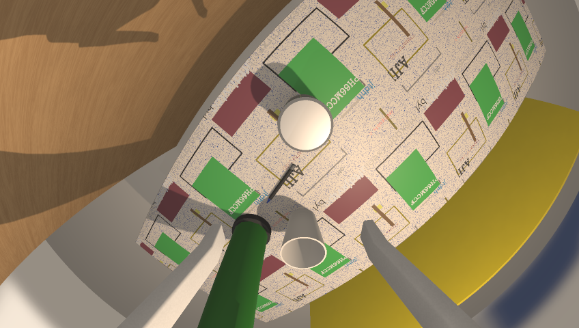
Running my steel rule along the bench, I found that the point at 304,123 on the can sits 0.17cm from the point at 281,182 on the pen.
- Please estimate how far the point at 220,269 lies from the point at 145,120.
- 53cm
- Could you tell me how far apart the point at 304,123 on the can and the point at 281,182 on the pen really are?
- 0.17cm can't be right. It looks like about 17.3cm.
